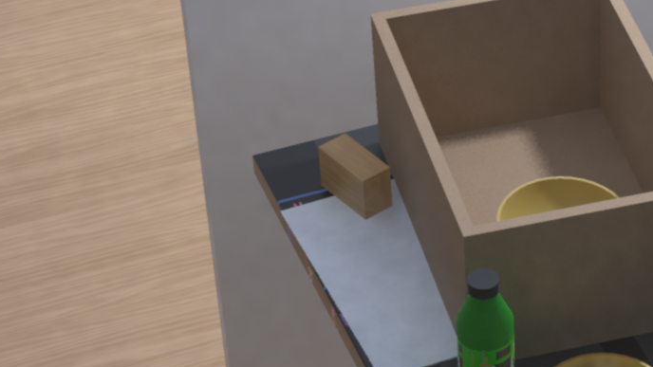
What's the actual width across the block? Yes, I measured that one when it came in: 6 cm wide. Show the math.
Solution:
Physical size ~ 6.0 cm (as stated)
Answer: 6.0 cm
